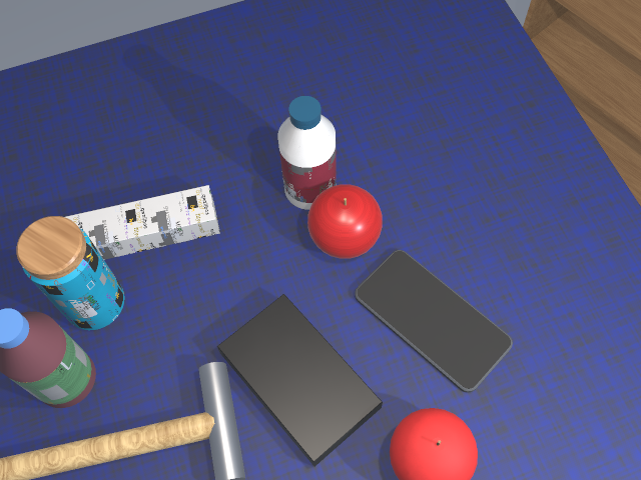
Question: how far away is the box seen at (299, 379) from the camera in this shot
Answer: It's about 70 cm away.

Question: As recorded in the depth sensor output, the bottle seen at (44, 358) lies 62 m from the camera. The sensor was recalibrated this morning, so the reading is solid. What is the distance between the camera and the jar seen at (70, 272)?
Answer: About 64 cm.

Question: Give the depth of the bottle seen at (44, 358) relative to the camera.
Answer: I think there's been a mix-up: it looks like 62 cm, not 62 m.

